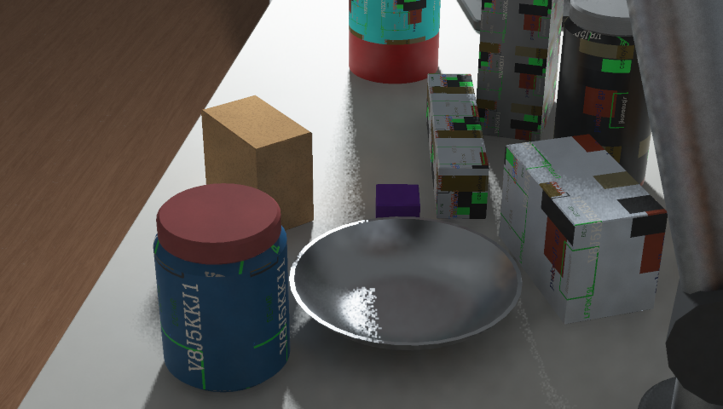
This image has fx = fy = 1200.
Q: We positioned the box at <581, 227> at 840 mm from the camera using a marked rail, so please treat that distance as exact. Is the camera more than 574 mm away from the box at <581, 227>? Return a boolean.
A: True
